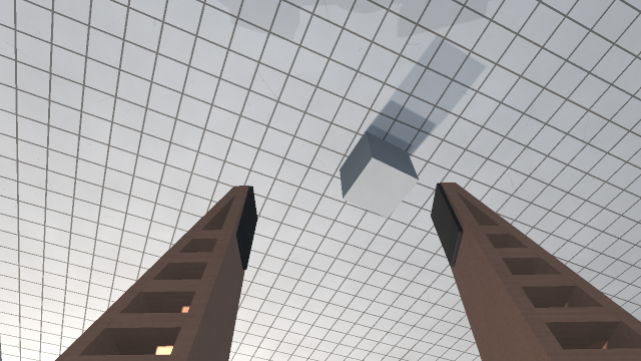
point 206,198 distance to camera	11.3 in
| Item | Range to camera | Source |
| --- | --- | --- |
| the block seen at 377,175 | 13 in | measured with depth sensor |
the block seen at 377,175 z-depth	13 in
